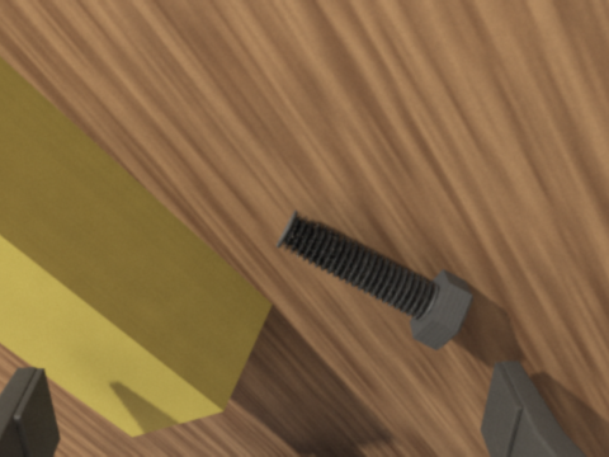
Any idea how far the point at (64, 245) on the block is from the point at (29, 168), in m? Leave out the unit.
0.019
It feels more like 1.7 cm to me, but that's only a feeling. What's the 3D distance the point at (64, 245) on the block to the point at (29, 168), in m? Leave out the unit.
0.019
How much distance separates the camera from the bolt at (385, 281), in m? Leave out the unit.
0.138
